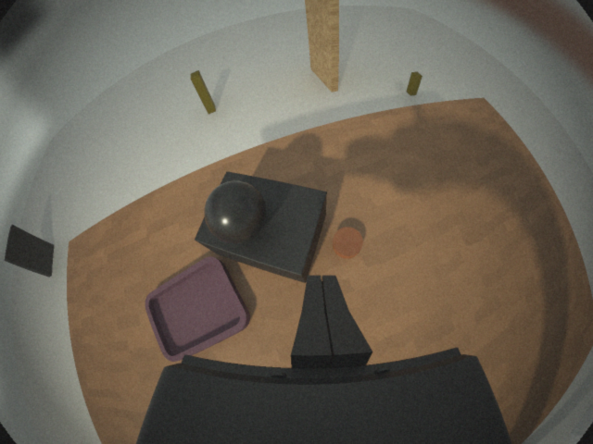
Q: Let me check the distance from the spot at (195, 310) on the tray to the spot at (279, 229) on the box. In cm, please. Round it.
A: approx. 14 cm
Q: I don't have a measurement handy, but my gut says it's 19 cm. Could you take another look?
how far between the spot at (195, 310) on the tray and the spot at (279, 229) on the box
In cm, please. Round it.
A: approx. 14 cm
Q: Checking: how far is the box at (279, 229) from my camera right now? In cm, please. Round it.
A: approx. 19 cm
